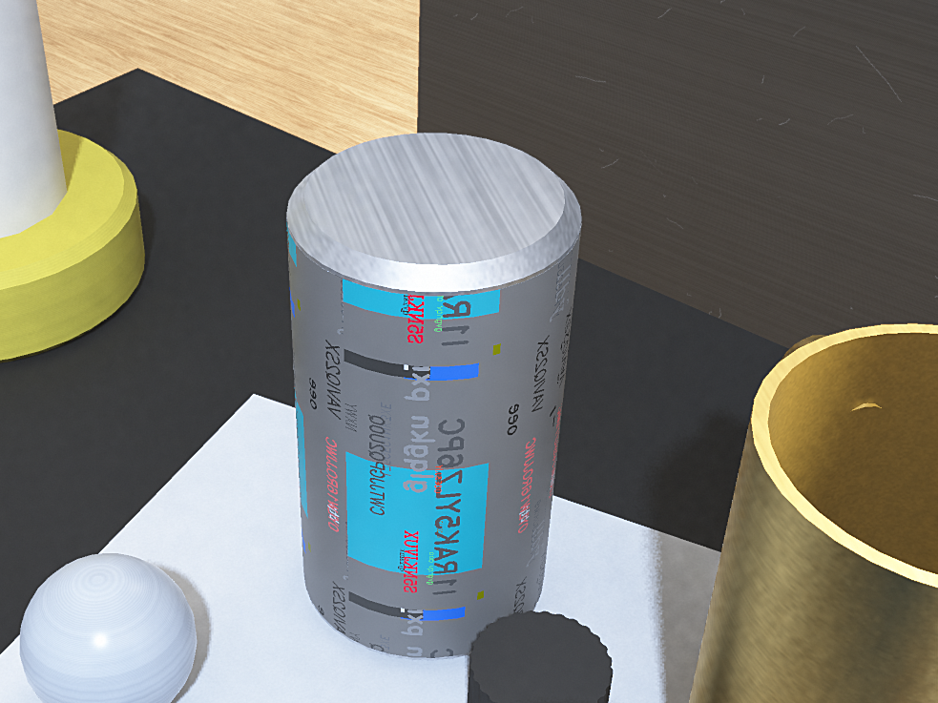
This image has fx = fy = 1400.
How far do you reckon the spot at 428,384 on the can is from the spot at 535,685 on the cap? 7.8cm.
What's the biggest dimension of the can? 13.2cm.
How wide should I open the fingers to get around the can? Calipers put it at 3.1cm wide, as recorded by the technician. 3.1cm.
